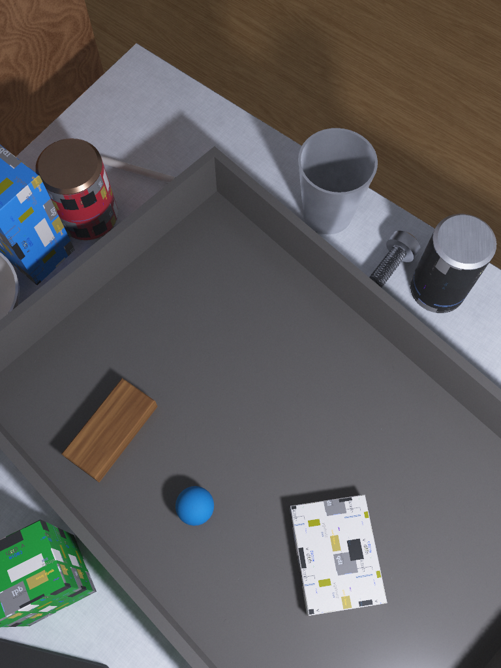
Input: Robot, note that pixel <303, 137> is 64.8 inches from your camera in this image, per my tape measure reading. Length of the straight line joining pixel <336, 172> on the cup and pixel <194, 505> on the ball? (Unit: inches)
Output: It comes to 16.5 inches.
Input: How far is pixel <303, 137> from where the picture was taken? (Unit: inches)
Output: From what you told me, 64.8 inches.
